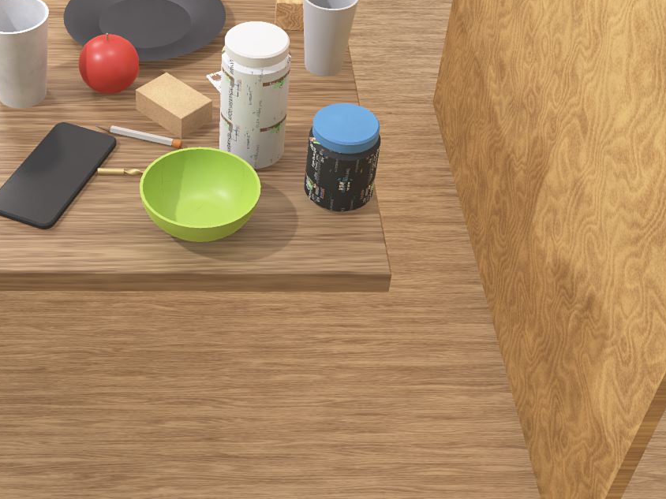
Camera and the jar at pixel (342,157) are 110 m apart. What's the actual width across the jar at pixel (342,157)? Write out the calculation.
110 m can't be right, so I'll go by the picture.
Depth ~ 108.5 cm
Edge pixels: (307, 153), (377, 161)
Size in pixels = sqrt((377 - 307)**2 + (161 - 153)**2) = 70 px
Focal length ~ 1060 px
True size = depth * size in pixels / focal length = 108.5 * 70 / 1060 = 7.2 cm
